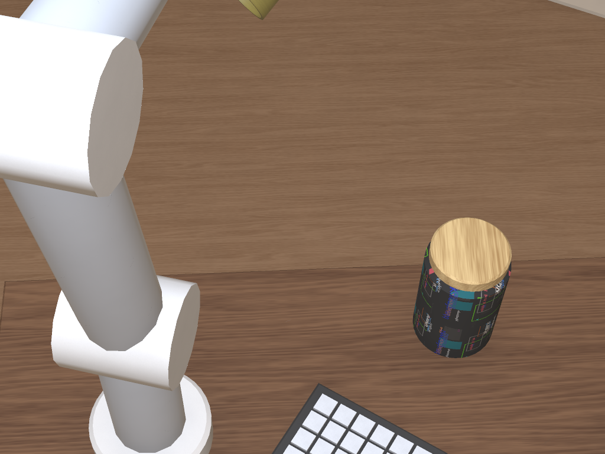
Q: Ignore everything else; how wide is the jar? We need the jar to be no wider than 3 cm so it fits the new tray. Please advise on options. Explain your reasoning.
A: Depth ≈ 95.0 cm
Endpoints: (421, 277), (502, 297)
Size in pixels = √((502 − 421)² + (297 − 277)²) = 83 px
Focal length ≈ 1100 px
Physical size = depth × size in pixels / focal length = 95.0 × 83 / 1100 = 7.2 cm
